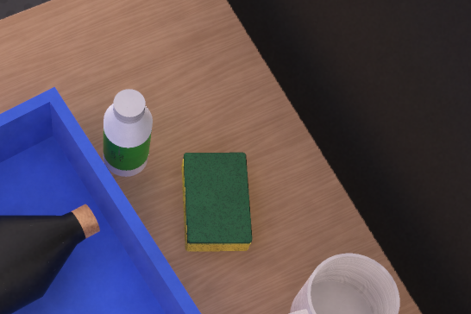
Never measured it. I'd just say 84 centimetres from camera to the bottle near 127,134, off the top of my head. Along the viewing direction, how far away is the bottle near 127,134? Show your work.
True size ≈ 4.5 cm
Opposite edges: (104, 132), (150, 133)
Size in the image = sqrt((150 - 104)^2 + (133 - 132)^2) = 46 px
Focal length ≈ 880 px
Depth = focal length * true size / size in the image = 880 * 4.5 / 46 = 86.1 cm
